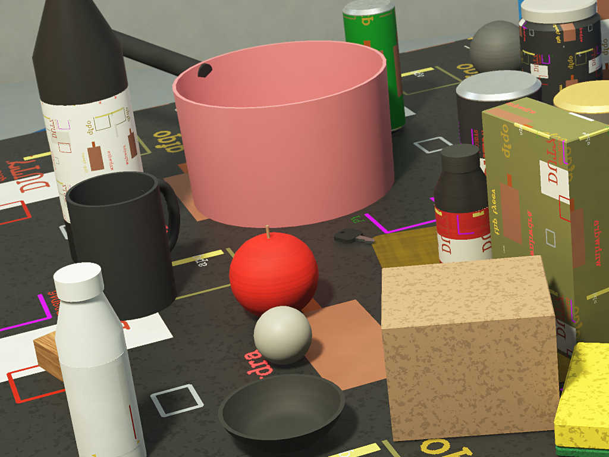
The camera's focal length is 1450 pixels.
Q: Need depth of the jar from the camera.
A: About 56.8 inches.
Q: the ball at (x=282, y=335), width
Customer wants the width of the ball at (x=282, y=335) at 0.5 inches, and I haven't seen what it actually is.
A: About 1.6 inches.
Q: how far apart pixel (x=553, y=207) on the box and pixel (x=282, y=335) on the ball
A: About 8.4 inches.
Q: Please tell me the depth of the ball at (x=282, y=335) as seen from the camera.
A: About 41 inches.
